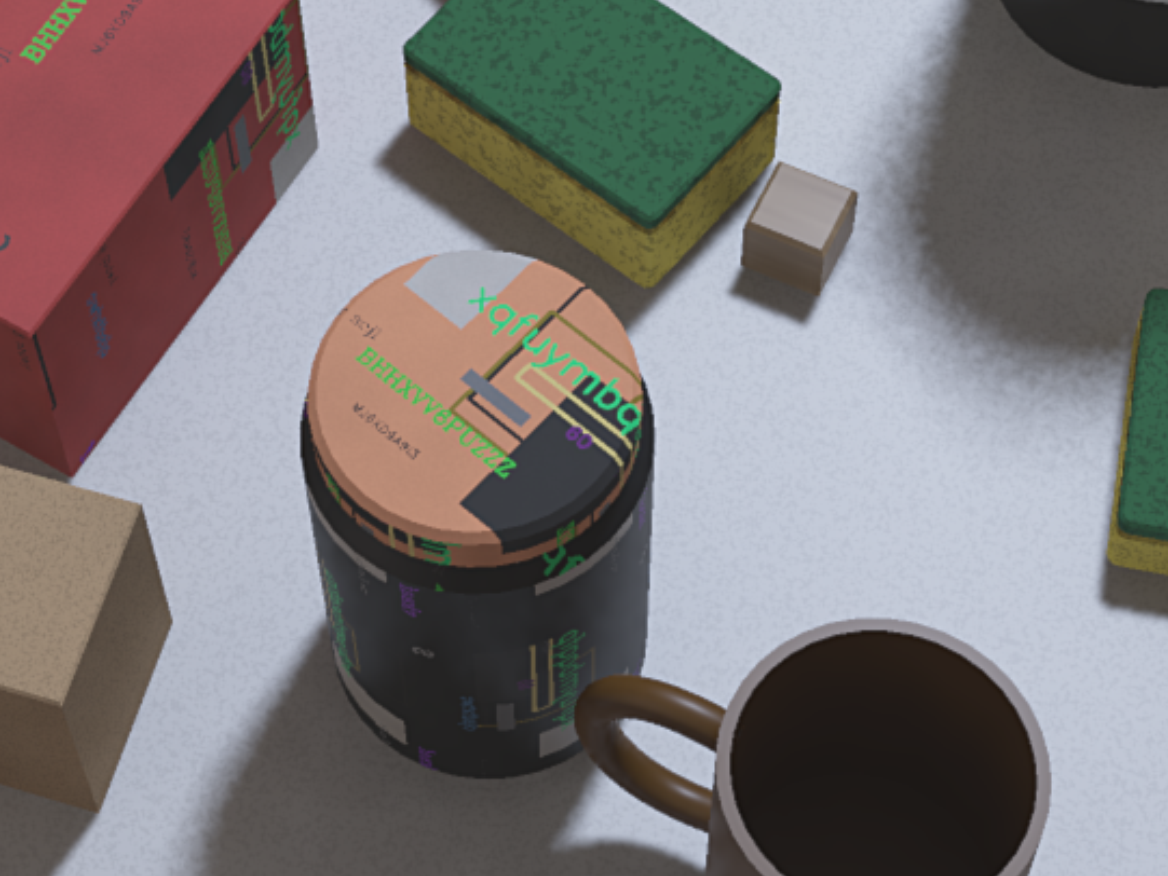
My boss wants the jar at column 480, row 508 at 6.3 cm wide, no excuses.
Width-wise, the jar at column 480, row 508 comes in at 7.4 cm.
